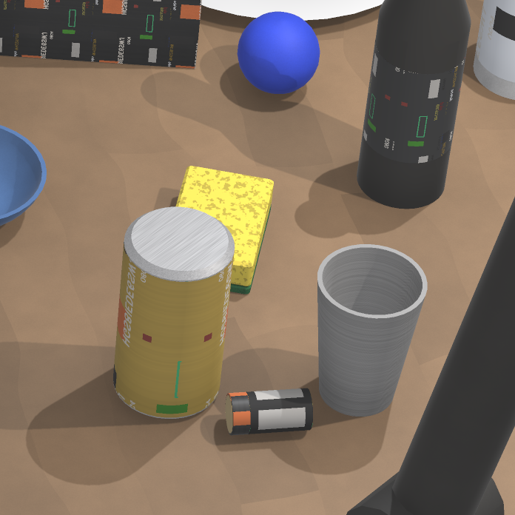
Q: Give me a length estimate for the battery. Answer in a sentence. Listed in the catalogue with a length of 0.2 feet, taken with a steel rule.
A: You said it's 0.2 feet.
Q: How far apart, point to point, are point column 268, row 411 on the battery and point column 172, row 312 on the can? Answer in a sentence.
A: I get 0.4 feet.
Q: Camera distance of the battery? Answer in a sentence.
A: It's 7.4 feet away.
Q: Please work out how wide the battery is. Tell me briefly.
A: 0.1 feet
